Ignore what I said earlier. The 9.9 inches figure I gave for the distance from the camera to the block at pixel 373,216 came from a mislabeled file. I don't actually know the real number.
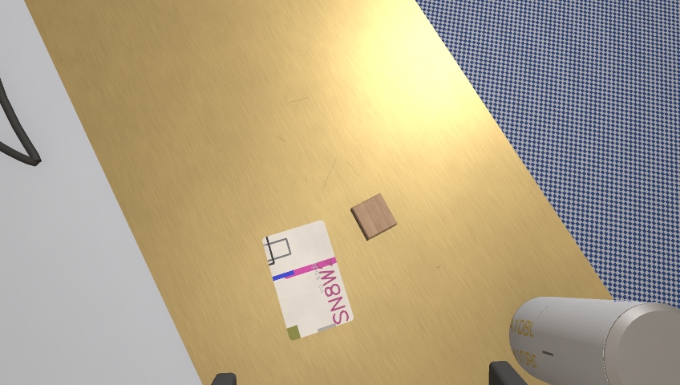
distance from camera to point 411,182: 14.2 inches
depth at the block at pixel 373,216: 13.3 inches
